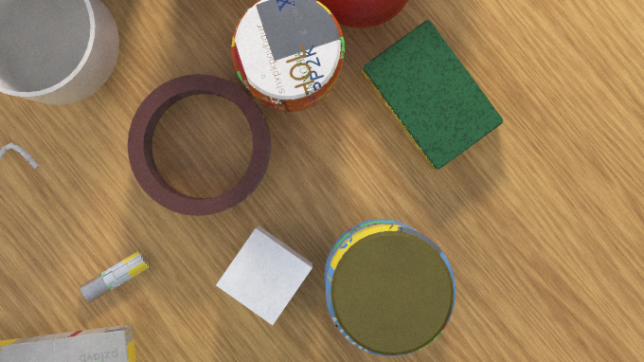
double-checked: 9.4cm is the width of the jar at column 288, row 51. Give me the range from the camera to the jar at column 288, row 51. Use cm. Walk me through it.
Real size = 9.4 cm (your figure)
Opposite edges: (243, 82), (336, 20)
Size in pixels = √((336 - 243)² + (82 - 20)²) = 112 px
Focal length ≈ 1290 px
Distance = focal length · real size / size in pixels = 1290 · 9.4 / 112 = 108.3 cm
